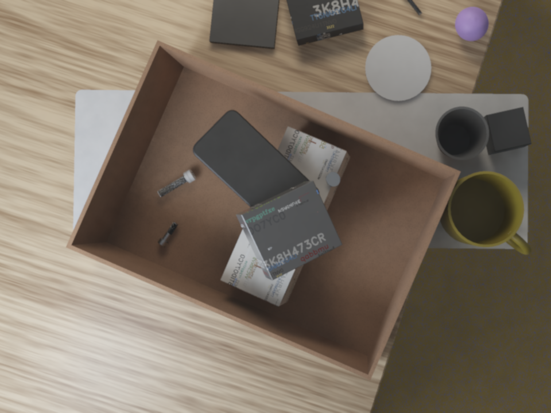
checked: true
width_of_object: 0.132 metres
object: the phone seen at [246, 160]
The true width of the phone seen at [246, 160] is 0.132 metres.
